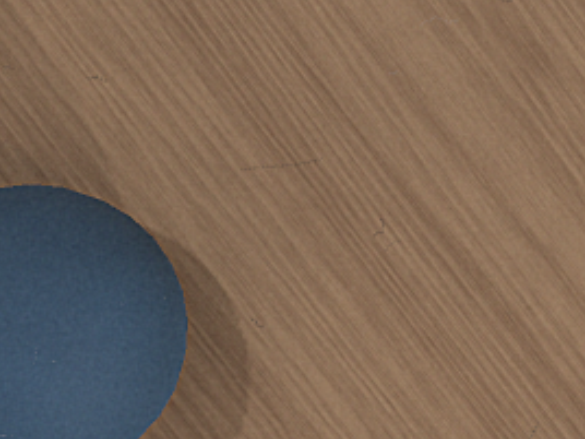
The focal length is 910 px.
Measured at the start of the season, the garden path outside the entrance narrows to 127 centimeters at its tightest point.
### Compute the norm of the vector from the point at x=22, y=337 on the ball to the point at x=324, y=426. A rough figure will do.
approx. 9 centimeters

